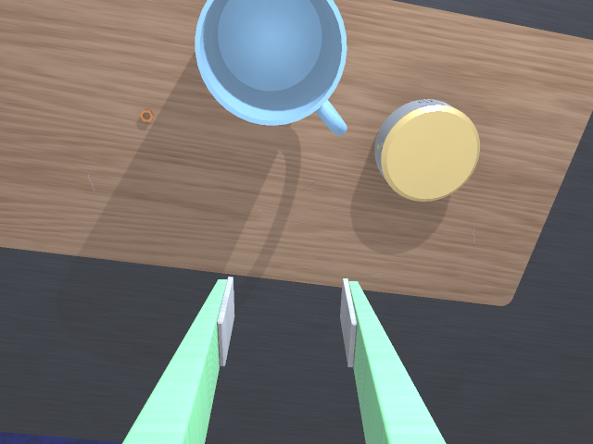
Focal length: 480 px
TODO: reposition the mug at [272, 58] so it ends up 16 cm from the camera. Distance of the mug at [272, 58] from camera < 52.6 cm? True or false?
True.
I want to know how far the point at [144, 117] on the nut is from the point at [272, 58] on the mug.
12 cm.
